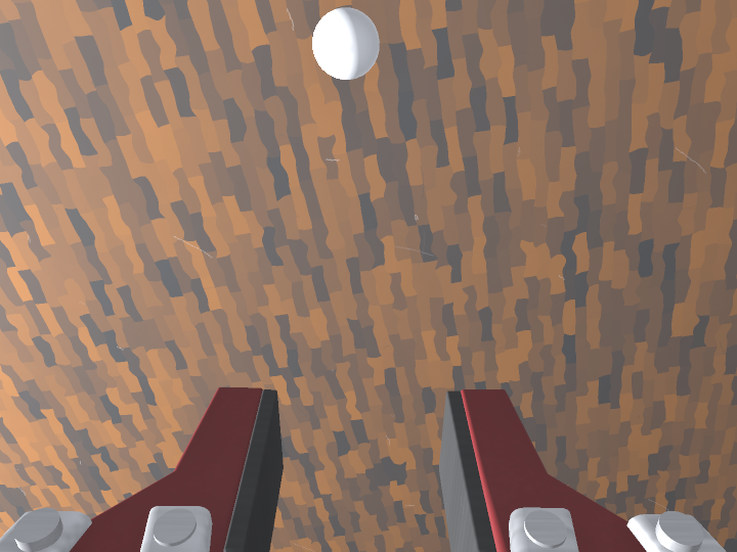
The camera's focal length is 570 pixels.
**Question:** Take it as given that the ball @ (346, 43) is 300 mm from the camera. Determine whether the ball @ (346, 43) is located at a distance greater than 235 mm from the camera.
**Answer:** Yes

